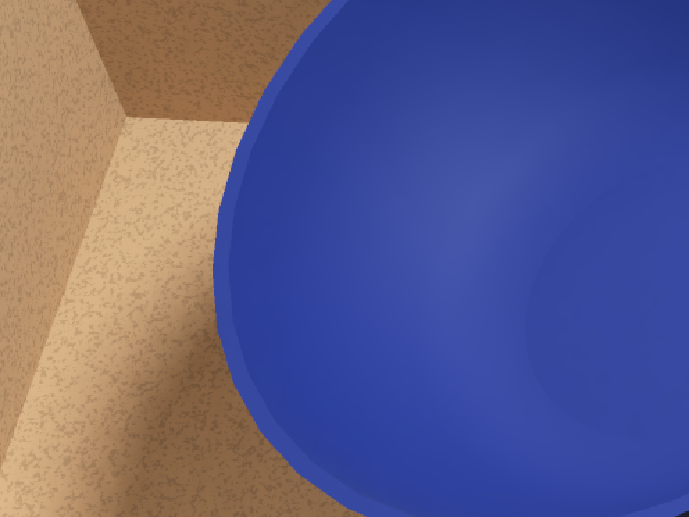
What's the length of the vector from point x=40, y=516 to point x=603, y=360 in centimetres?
14.8
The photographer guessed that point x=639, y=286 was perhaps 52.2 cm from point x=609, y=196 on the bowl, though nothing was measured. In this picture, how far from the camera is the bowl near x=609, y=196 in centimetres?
93.8
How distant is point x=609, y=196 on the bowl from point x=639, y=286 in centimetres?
2.1
